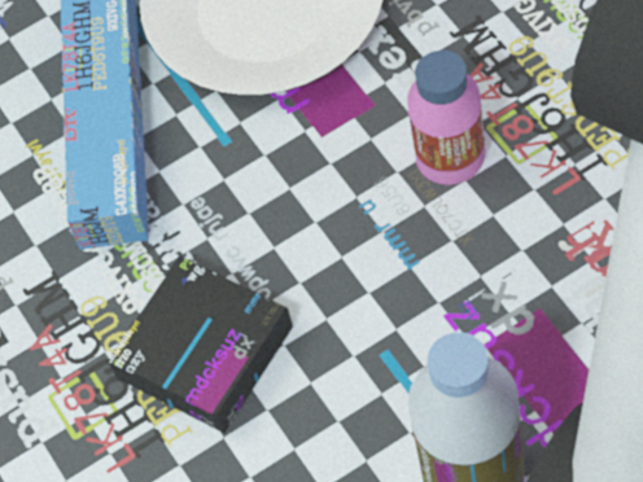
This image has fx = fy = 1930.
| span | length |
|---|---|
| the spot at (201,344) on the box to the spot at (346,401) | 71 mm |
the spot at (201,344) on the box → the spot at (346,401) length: 71 mm
